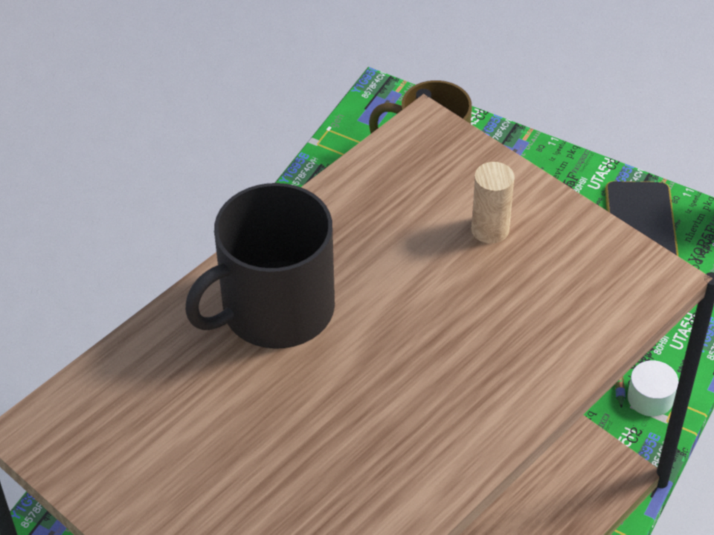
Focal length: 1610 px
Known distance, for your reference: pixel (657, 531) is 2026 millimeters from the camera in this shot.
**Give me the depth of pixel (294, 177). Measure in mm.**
1447

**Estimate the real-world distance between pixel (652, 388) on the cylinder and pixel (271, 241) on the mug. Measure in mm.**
380

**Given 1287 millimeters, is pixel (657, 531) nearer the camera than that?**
No

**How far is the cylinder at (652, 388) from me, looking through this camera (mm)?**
1263

